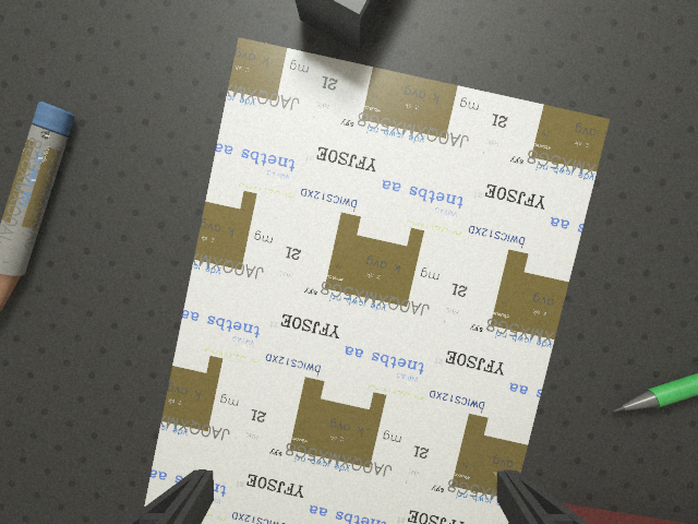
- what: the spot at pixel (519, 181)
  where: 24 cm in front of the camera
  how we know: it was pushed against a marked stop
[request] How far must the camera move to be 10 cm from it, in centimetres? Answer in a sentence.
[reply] That would be 14 cm.
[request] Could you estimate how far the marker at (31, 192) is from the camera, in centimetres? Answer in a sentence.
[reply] The depth is 23 cm.
